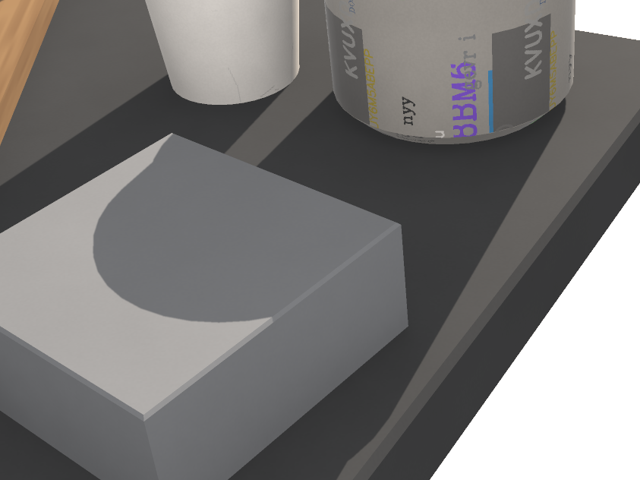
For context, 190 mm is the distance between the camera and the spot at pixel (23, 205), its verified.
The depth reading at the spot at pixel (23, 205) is 190 mm.
